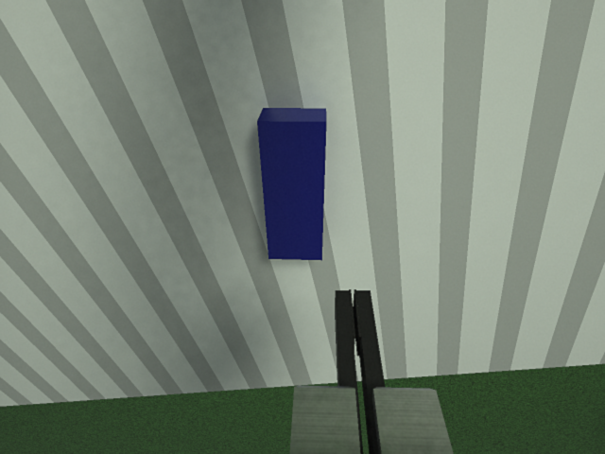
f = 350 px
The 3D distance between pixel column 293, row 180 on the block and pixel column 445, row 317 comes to 8.4 in.
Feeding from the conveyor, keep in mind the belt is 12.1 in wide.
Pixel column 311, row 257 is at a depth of 10.4 in.
